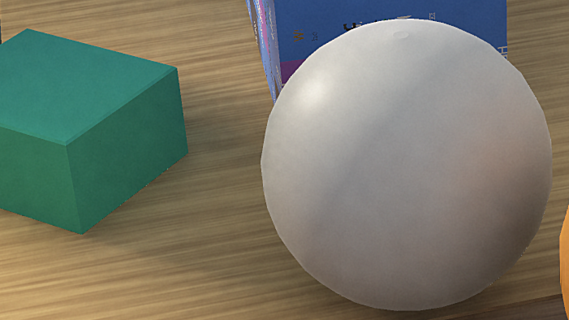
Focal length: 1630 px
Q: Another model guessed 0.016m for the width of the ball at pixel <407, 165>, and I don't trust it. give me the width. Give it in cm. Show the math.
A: Depth ~ 35.7 cm
Endpoints: (260, 164), (552, 164)
Apparent size = 552 - 260 = 292 px
True size = depth * apparent size / focal length = 35.7 * 292 / 1630 = 6.4 cm
